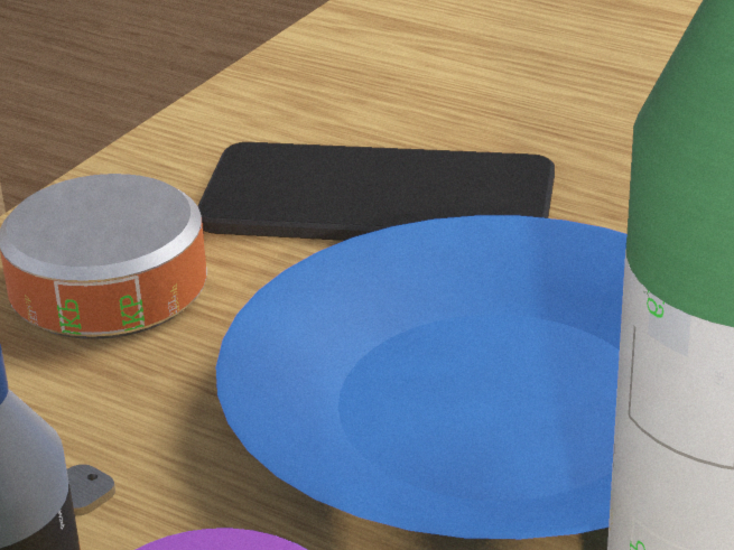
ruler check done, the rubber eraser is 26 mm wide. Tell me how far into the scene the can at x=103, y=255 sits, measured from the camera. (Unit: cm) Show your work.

Actual size ~ 8.3 cm
Opposite edges: (3, 273), (203, 239)
Apparent size = sqrt((203 - 3)**2 + (273 - 239)**2) = 203 px
Focal length ~ 1770 px
Distance from the camera = focal length * actual size / apparent size = 1770 * 8.3 / 203 = 72.4 cm
